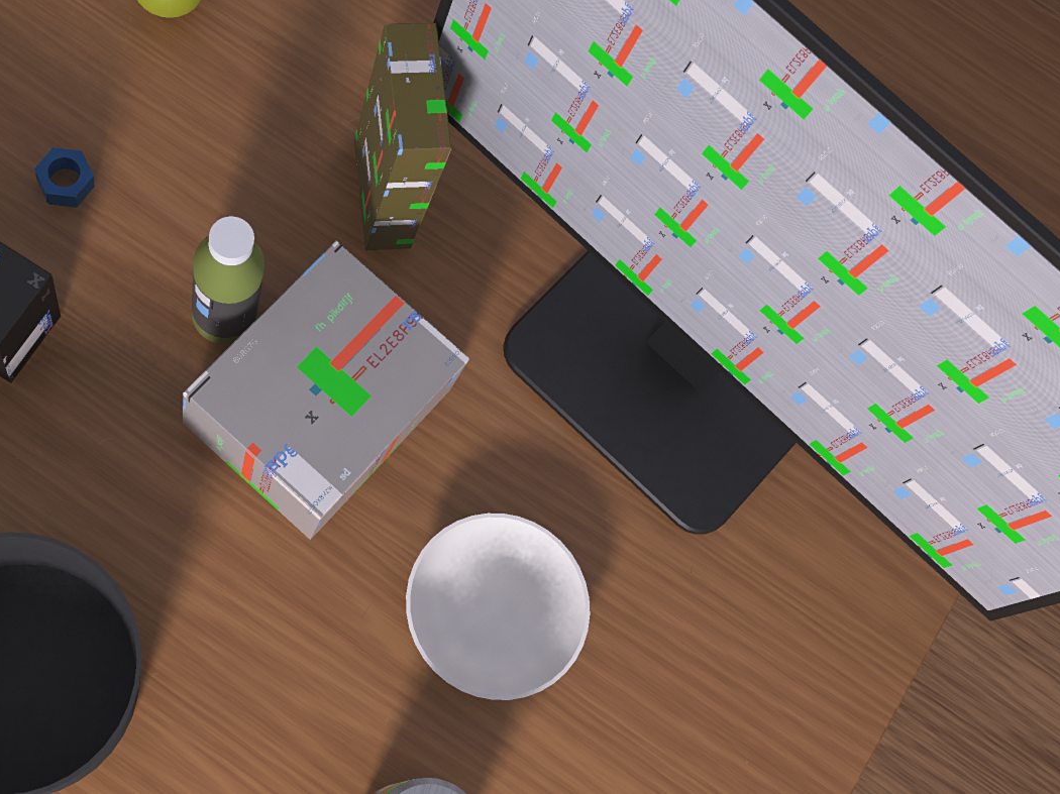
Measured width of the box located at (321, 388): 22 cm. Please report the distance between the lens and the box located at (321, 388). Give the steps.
Physical size ~ 22.0 cm (your figure)
Endpoints: (239, 474), (402, 299)
Size in the image = sqrt((402 - 239)**2 + (474 - 299)**2) = 239 px
Focal length ~ 1510 px
Distance from the camera = focal length * physical size / size in the image = 1510 * 22.0 / 239 = 139.0 cm
